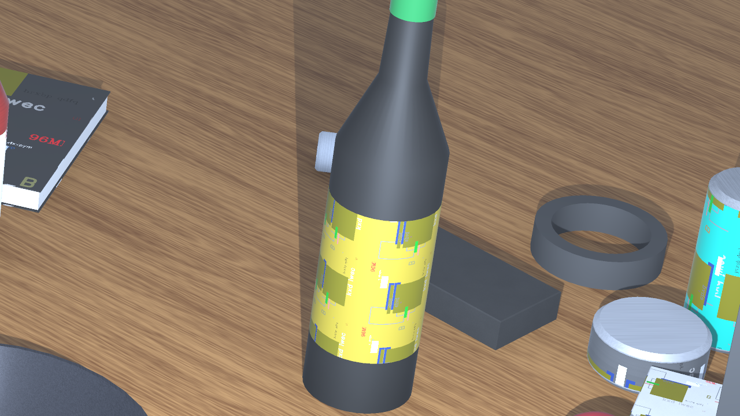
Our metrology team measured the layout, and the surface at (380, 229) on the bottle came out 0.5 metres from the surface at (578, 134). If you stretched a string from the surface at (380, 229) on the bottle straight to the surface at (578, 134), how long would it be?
0.5 metres

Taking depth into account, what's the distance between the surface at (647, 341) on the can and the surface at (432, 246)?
0.19 metres

